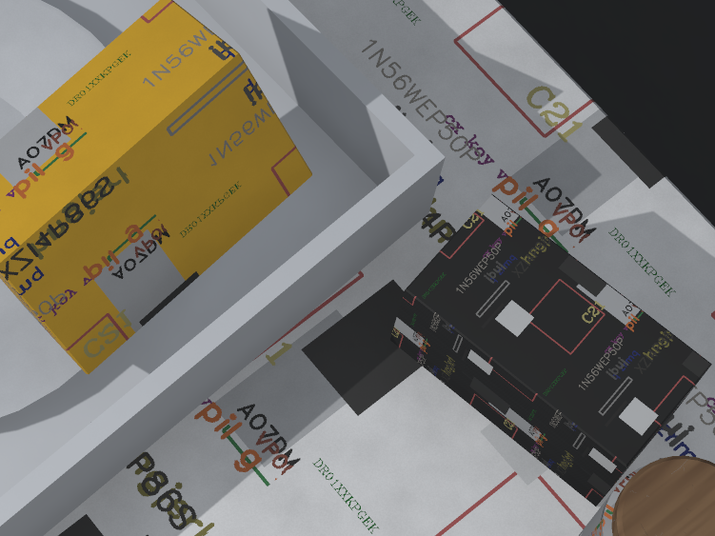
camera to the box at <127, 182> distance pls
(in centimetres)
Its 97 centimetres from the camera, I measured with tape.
97 cm
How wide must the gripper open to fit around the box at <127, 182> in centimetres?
15.3 cm
